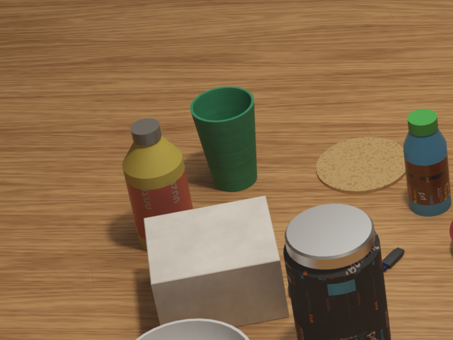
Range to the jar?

1.35 meters

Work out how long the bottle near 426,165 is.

0.12 meters

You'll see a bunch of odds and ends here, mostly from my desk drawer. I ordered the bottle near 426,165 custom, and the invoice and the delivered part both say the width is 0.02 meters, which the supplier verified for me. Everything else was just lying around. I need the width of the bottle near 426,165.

0.02 meters

